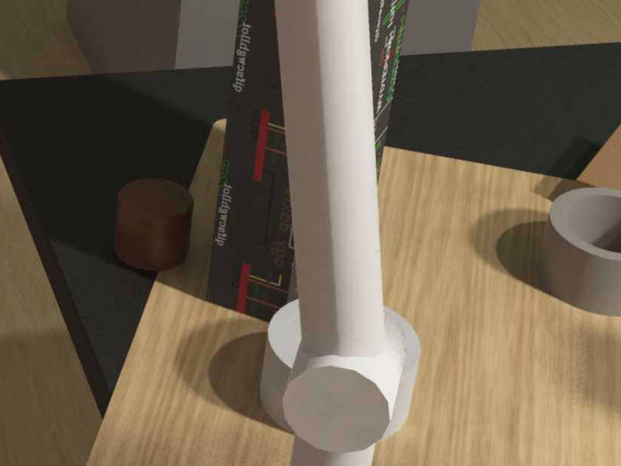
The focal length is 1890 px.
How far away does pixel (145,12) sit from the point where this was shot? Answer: 8.4ft.
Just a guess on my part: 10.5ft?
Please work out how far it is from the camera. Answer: 8.4ft.
